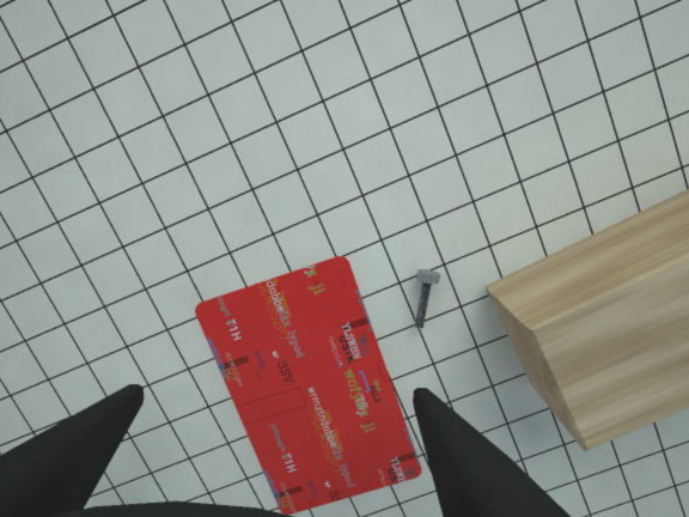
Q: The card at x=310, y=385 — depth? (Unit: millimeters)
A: 166 mm
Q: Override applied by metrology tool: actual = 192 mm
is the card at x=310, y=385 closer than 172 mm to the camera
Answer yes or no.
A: no
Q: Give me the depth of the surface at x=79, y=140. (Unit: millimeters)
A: 169 mm
